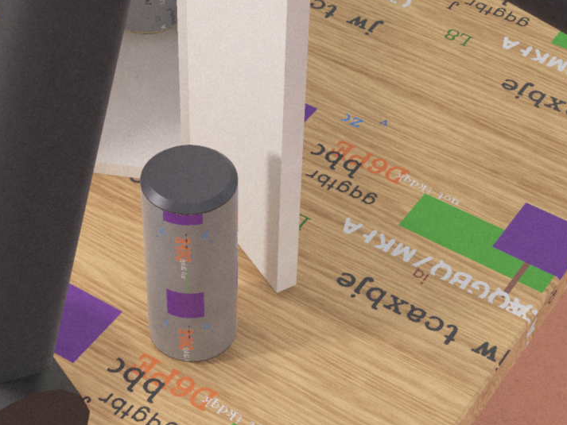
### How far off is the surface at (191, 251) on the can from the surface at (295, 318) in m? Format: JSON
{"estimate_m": 0.123}

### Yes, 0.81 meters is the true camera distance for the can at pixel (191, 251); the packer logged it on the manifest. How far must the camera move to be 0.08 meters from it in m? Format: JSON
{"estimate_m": 0.73}

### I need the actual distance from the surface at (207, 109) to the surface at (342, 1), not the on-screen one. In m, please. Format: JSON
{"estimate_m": 0.254}

